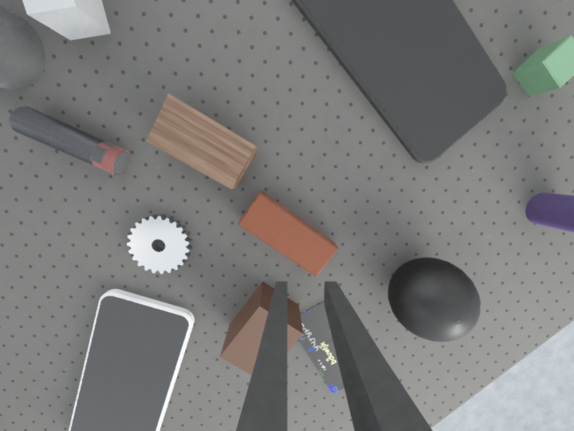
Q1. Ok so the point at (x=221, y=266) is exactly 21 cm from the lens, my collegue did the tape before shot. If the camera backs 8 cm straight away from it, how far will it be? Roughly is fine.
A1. It works out to 29 cm.

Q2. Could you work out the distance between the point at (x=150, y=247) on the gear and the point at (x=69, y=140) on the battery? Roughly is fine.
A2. Straight line: 9 cm.

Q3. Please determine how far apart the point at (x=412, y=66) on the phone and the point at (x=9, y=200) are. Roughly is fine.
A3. I get 32 cm.

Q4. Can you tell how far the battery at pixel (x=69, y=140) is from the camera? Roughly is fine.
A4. That's 17 cm.

